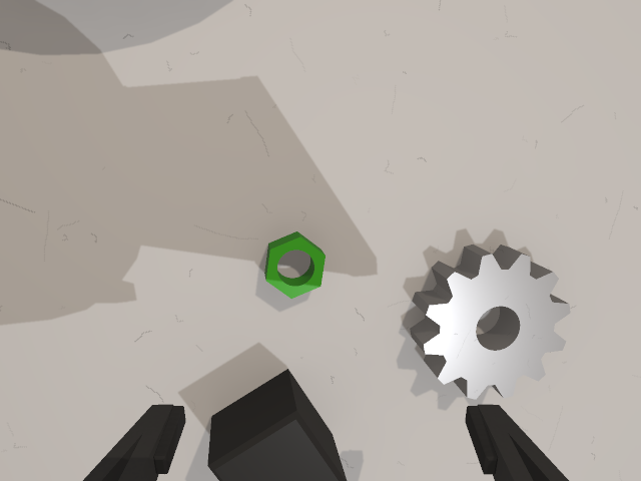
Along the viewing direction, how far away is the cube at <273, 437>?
14.1 cm, roughly.
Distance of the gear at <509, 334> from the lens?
Estimated at 16.7 cm.
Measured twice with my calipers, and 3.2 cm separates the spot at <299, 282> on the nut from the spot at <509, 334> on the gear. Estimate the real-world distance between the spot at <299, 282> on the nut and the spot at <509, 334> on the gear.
It's 3.2 cm.
